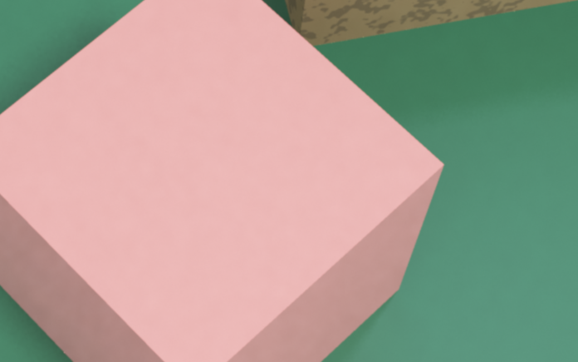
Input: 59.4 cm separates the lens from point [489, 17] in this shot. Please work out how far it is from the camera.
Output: From what you told me, 59.4 cm.
